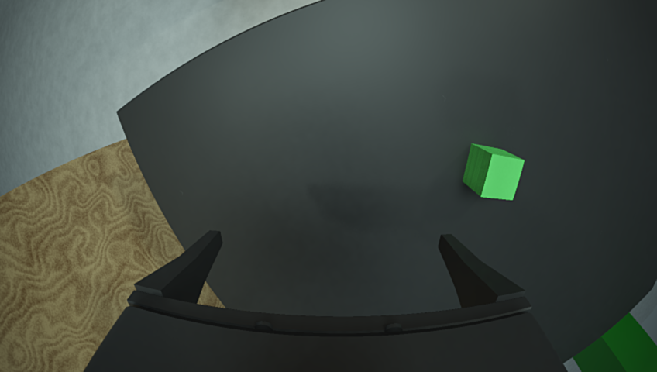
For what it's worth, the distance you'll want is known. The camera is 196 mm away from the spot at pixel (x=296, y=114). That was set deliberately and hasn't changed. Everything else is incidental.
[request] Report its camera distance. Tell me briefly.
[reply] The camera is 196 mm from the spot at pixel (x=296, y=114).
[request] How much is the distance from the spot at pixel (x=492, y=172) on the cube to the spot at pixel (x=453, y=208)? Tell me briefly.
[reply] 58 mm
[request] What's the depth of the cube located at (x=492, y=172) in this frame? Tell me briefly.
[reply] 174 mm from the camera.
